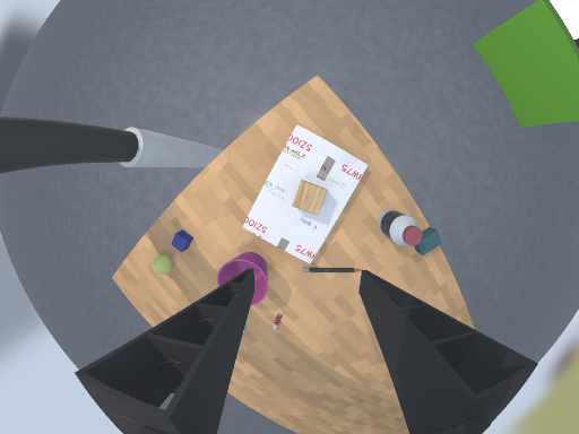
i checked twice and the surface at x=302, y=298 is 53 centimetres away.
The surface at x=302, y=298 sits 53 centimetres from the camera.
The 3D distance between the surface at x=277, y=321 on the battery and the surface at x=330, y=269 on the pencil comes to 19.4 centimetres.
